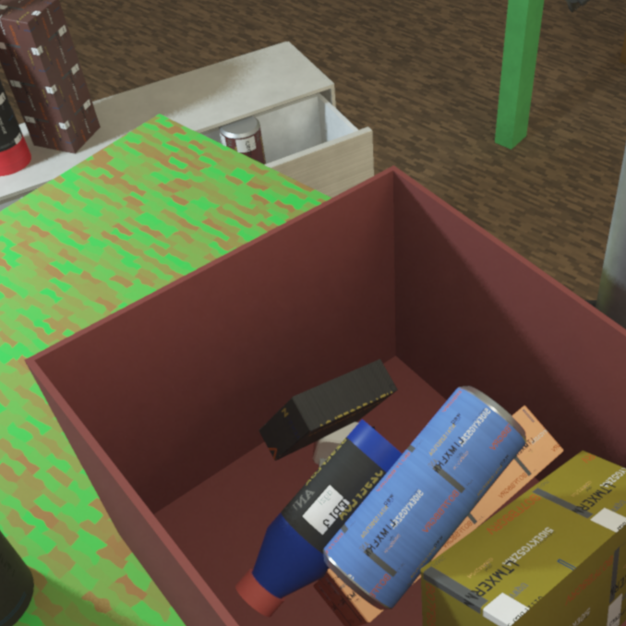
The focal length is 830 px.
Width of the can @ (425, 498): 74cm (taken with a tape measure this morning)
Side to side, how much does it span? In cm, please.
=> I think there's been a mix-up: it looks like 5.1cm, not 74cm.
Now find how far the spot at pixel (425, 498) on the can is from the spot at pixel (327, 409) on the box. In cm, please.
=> 15.3cm
